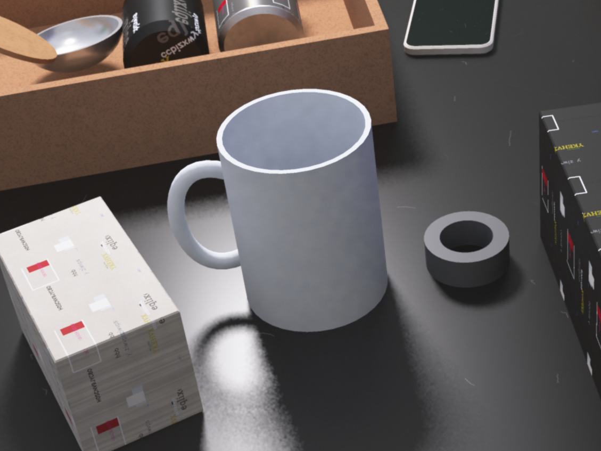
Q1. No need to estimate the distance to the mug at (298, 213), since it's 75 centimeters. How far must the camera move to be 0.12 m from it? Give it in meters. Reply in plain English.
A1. It works out to 0.63 m.

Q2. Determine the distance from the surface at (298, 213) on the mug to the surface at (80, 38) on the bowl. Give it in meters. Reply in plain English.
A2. 0.469 m

